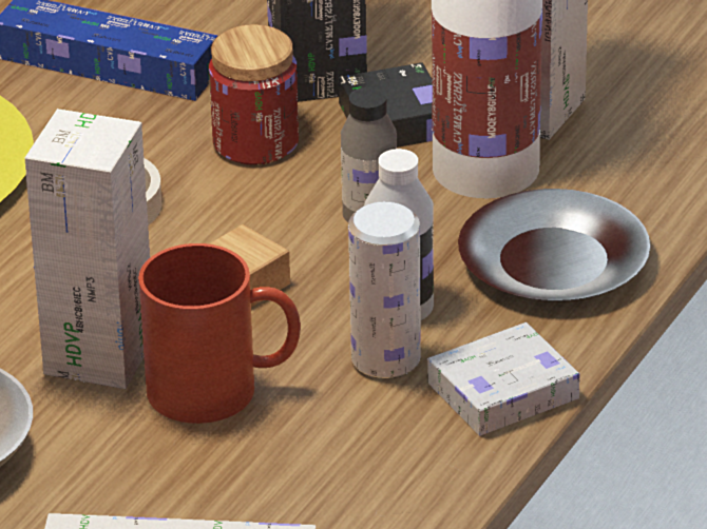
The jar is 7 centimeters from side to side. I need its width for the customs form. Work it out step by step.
Real span = 7.0 cm (from the question)
There's nothing to calculate: the width is 7.0 cm.
